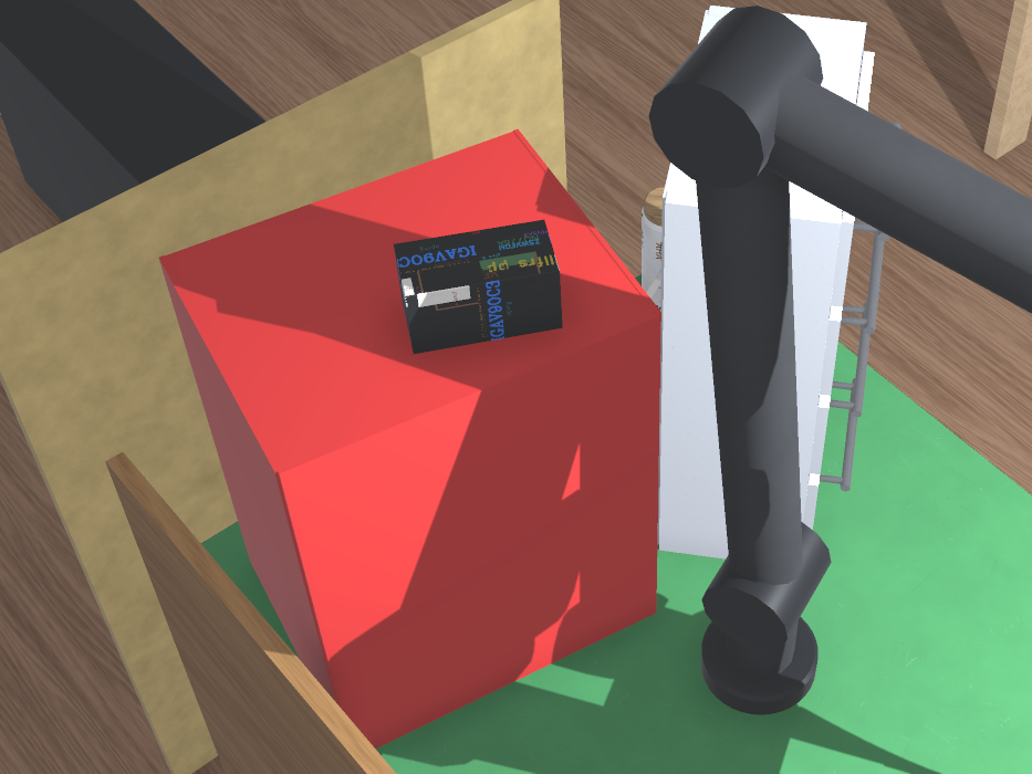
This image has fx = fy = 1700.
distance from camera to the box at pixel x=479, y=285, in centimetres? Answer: About 142 centimetres from the camera.
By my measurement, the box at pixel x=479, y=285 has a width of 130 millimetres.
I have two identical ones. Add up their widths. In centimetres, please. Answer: Going by the figure you gave, it's 26 centimetres.
